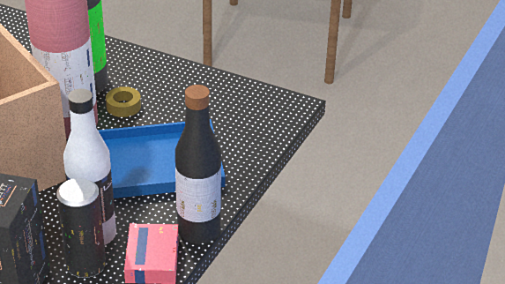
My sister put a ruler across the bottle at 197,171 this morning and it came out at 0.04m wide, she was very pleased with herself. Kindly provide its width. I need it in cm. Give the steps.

True size = 4.0 cm (from the question)
No estimate is needed, so the answer is 4.0 cm.
